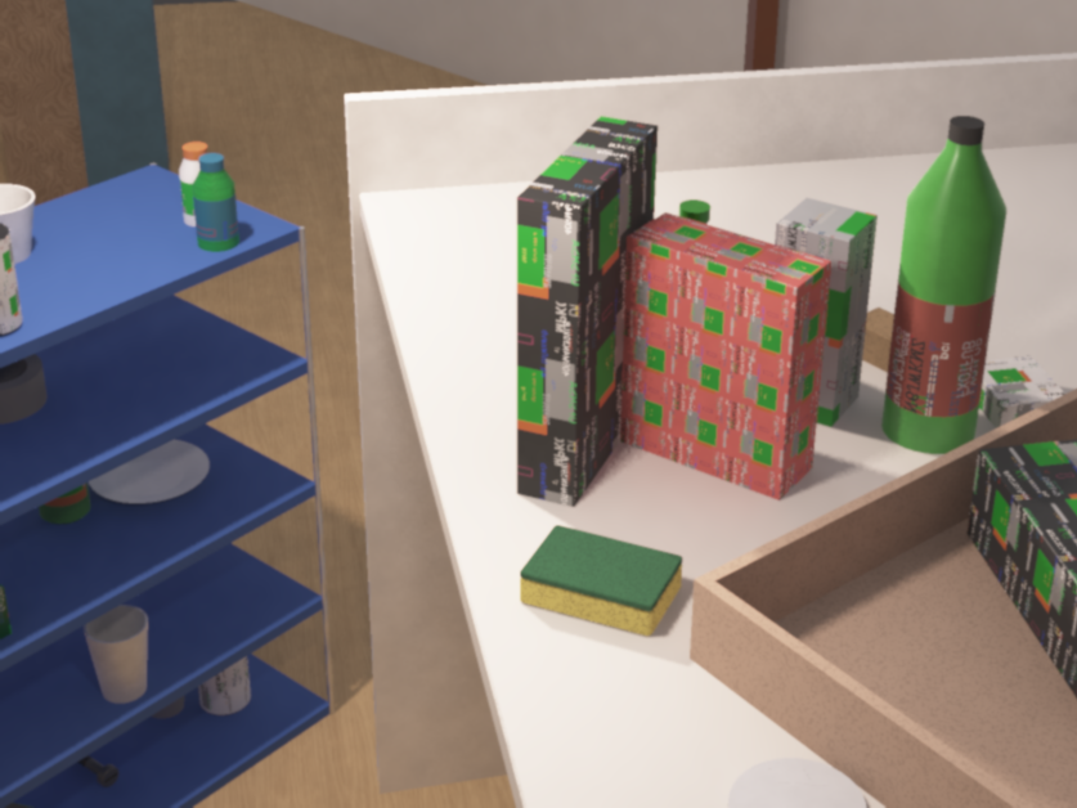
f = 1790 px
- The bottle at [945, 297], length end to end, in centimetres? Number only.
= 32
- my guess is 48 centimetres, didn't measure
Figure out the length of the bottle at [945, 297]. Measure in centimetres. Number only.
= 32
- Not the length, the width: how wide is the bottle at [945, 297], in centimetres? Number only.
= 9
